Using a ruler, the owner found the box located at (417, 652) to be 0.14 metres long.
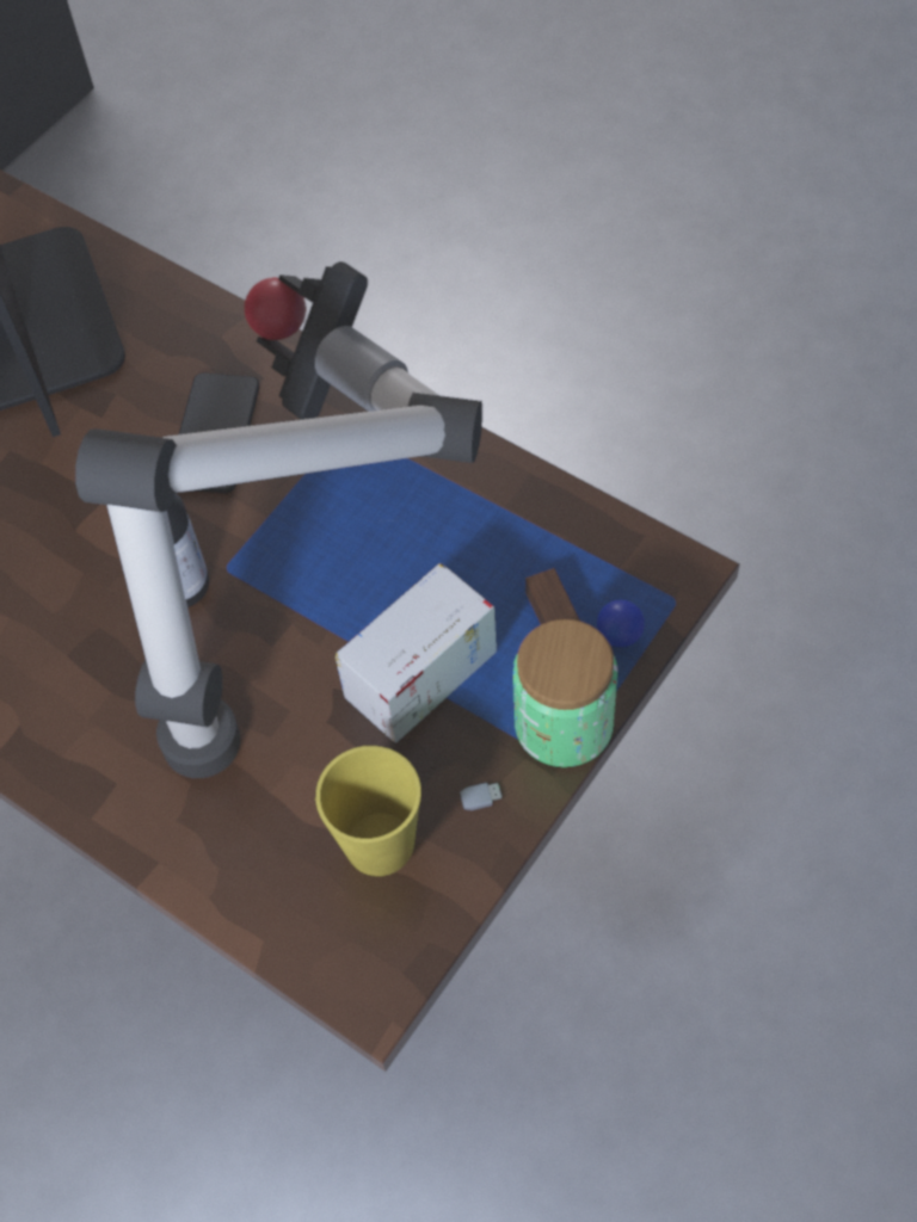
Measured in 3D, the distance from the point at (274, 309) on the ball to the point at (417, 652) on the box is 0.32 metres.
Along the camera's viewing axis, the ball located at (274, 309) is 1.33 metres out.
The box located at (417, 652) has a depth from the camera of 1.28 metres.
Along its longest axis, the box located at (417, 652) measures 0.14 metres.
